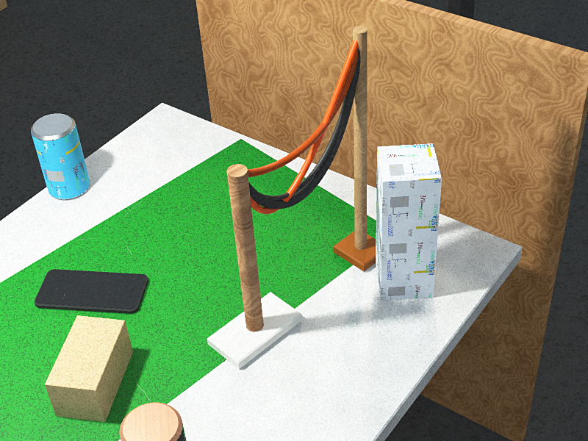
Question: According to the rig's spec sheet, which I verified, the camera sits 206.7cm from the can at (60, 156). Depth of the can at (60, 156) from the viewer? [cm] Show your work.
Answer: Depth: about 206.7 cm (your figure)
There's nothing to calculate: the depth is 206.7 cm.
